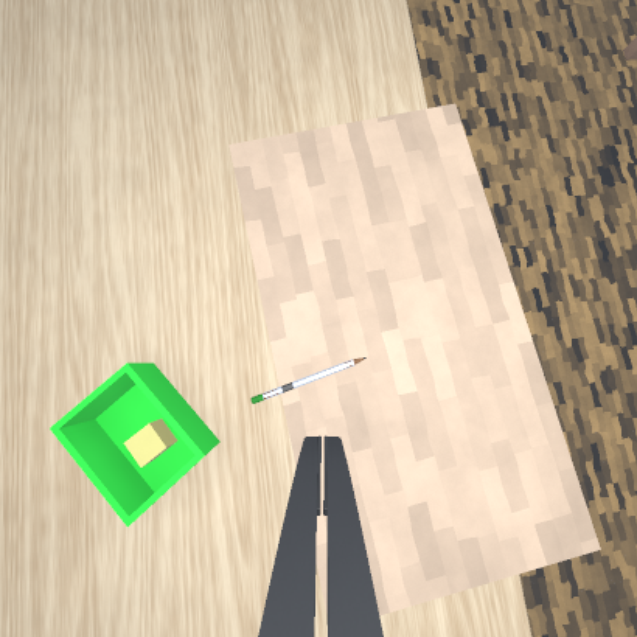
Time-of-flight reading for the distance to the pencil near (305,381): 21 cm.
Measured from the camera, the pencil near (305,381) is 21 cm away.
